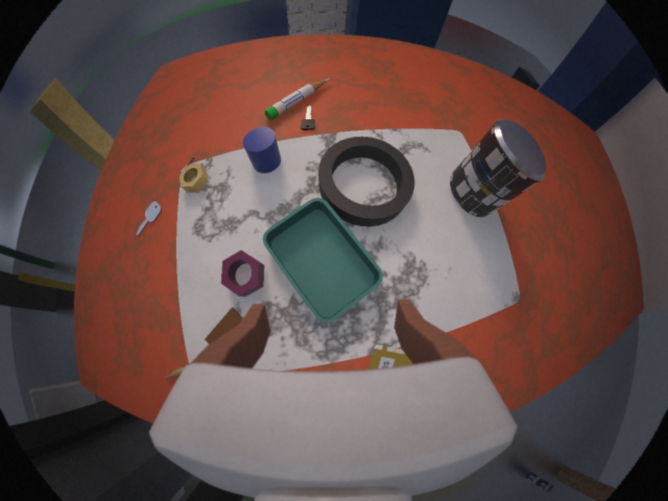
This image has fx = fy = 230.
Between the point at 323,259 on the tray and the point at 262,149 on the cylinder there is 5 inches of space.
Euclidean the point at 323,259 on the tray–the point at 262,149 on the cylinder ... 5 inches.
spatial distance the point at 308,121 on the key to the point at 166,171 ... 8 inches.
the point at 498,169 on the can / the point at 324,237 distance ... 7 inches.
